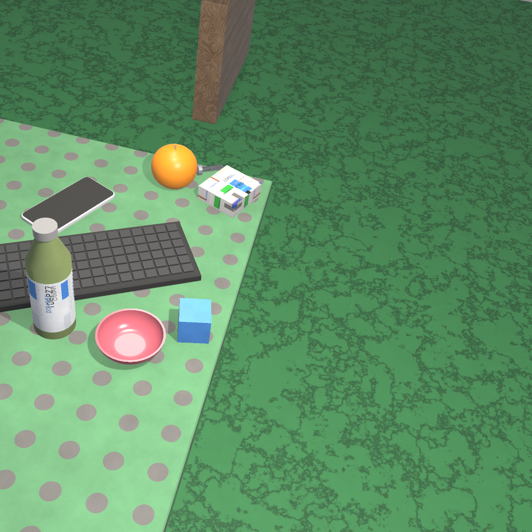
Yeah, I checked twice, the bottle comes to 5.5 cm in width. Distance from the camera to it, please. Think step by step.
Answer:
Real size = 5.5 cm (given)
Endpoints: (27, 280), (72, 276)
Size in pixels = √((72 - 27)² + (280 - 276)²) = 45 px
Focal length ≈ 700 px
Distance = focal length · real size / size in pixels = 700 · 5.5 / 45 = 85.6 cm
